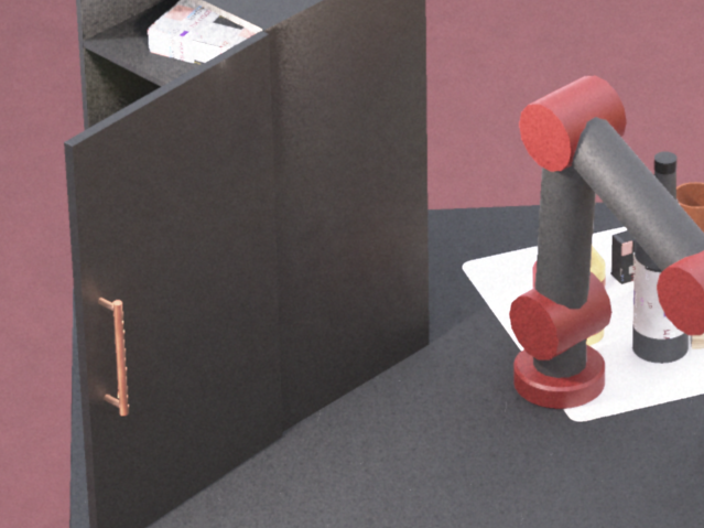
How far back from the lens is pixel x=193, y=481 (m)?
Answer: roughly 5.11 m
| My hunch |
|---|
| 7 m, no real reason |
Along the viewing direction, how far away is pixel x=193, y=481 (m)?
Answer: roughly 5.11 m
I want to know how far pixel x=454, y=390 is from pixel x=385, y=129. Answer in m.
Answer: roughly 0.39 m
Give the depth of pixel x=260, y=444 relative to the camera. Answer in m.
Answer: roughly 5.2 m
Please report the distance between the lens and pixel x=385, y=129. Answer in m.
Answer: roughly 5.15 m
